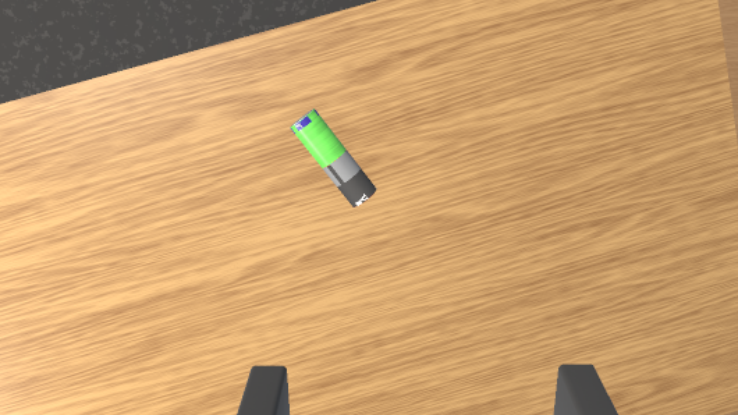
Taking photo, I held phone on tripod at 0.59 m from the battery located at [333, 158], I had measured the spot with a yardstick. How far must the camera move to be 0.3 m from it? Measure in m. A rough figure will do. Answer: That comes to 0.29 m.
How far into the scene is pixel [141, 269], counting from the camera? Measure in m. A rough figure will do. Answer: It's 0.62 m away.
